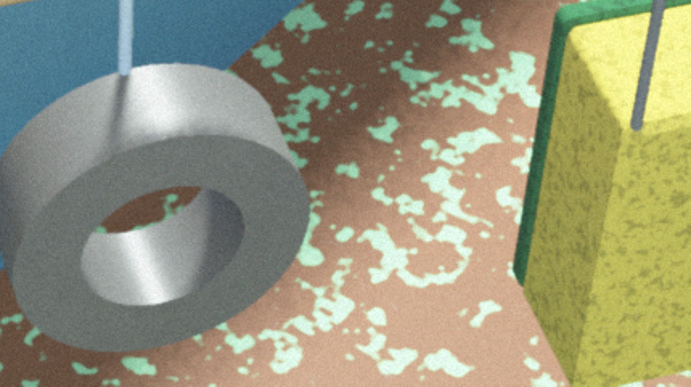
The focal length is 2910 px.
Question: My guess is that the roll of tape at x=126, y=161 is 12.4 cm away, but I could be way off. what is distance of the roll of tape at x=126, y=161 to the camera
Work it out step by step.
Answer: Physical span ≈ 5.6 cm
Edges: (6, 271), (284, 144)
Span in the image = √((284 - 6)² + (271 - 144)²) = 306 px
Distance = focal length × physical span / span in the image = 2910 × 5.6 / 306 = 53.3 cm
